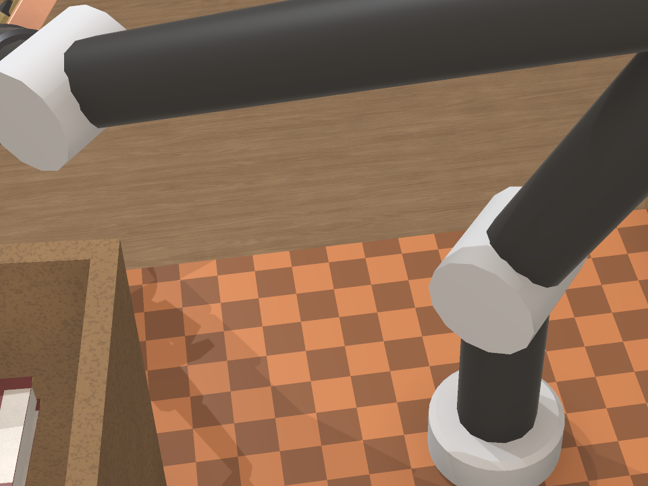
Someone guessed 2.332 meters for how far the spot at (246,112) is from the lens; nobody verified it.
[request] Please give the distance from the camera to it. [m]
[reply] 2.261 meters
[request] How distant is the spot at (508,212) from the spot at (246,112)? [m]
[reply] 1.561 meters
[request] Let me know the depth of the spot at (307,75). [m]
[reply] 0.665 meters
